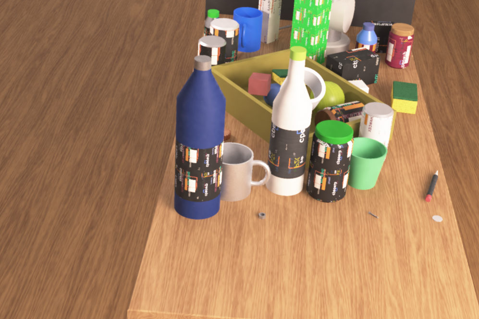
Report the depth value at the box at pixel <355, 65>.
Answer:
2.08 meters.
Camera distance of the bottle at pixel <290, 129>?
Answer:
1.6 meters.
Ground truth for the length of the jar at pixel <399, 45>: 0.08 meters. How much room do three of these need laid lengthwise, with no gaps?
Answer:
0.24 meters.
